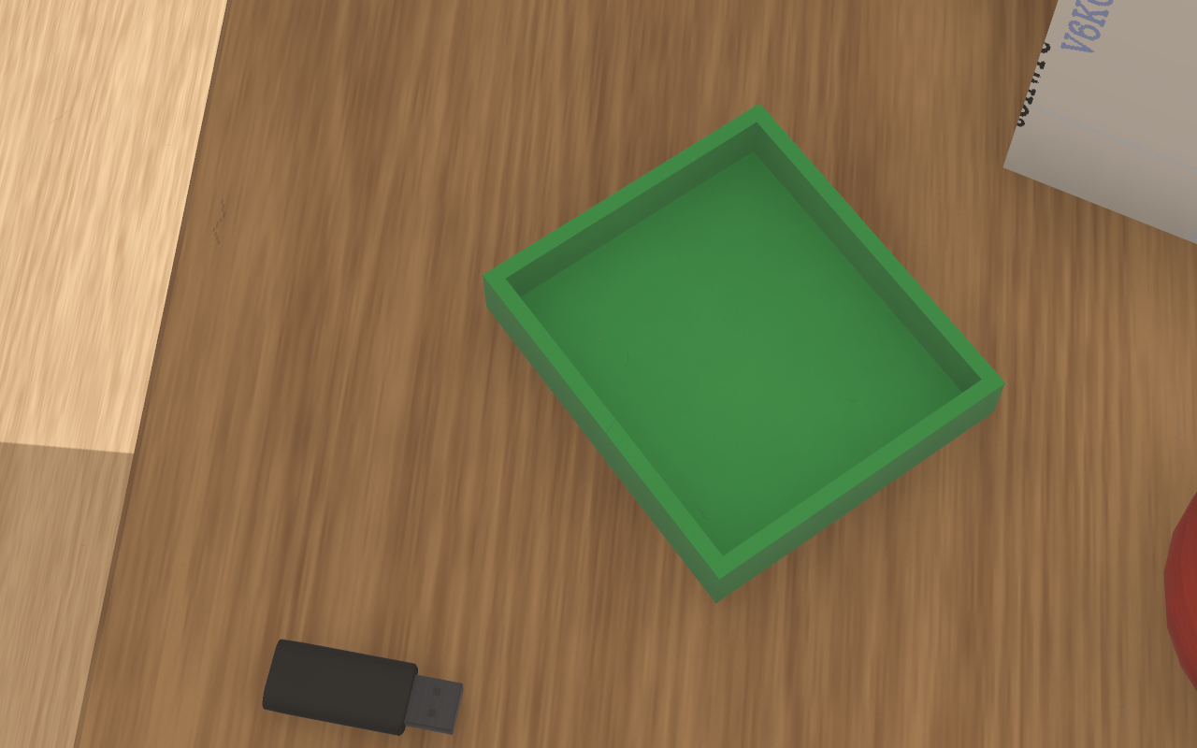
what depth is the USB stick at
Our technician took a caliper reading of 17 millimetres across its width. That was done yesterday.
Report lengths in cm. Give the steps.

Physical span ≈ 1.7 cm (from the question)
Edges: (356, 726), (370, 656)
Span in pixels = √((370 - 356)² + (726 - 656)²) = 71 px
Focal length ≈ 2090 px
Distance from the camera = focal length × physical span / span in pixels = 2090 × 1.7 / 71 = 50.0 cm
